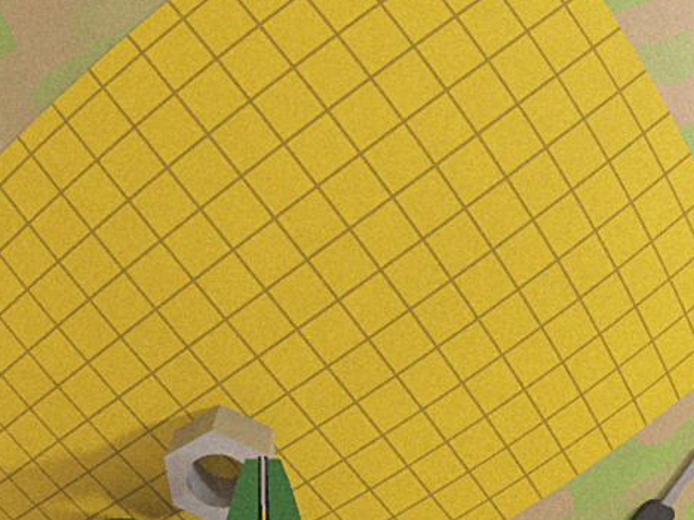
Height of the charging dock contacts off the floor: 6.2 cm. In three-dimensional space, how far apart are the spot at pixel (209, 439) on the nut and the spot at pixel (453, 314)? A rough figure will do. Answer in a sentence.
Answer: They're about 10 cm apart.
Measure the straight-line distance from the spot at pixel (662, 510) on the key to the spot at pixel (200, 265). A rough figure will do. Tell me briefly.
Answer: Roughly 24 cm.
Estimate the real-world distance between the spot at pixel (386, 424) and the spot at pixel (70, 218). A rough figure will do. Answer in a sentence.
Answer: That's roughly 14 cm.
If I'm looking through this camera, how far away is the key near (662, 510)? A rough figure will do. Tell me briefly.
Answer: Approximately 25 cm.
